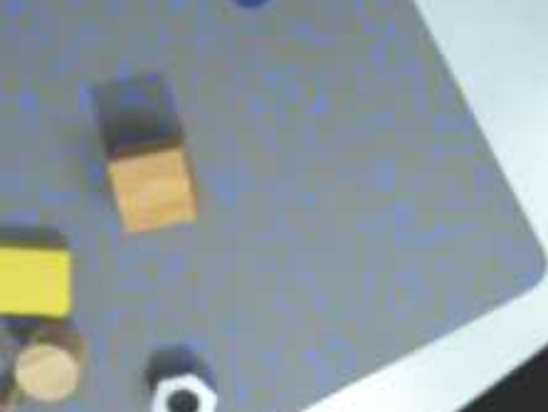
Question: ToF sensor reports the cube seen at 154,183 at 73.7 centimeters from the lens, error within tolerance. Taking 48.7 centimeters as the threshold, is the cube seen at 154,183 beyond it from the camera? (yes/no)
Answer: Yes.

